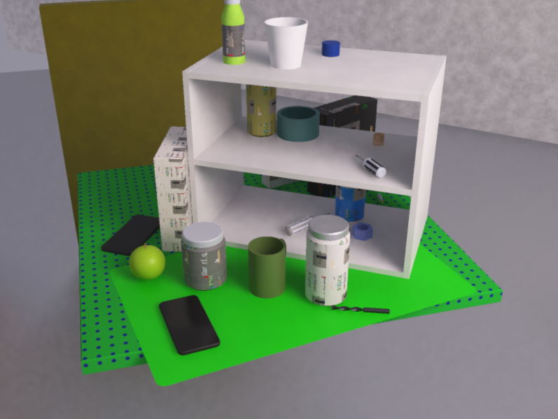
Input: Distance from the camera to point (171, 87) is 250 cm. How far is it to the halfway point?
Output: 125 cm.
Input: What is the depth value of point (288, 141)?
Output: 140.3 cm.
